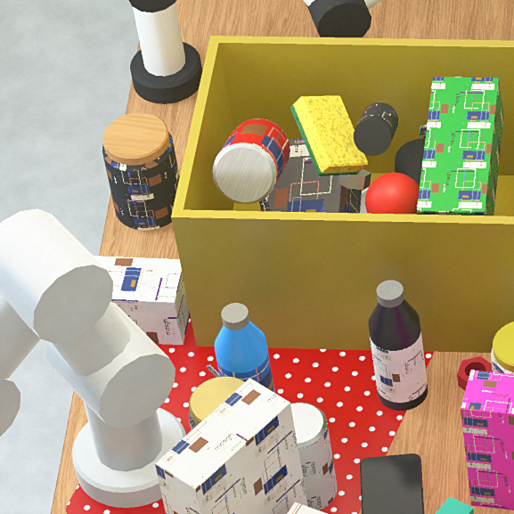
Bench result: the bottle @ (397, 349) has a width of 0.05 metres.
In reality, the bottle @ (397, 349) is 0.05 metres wide.
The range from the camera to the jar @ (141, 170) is 3.38 metres.
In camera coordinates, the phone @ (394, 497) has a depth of 3.18 metres.
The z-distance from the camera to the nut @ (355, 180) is 3.31 metres.
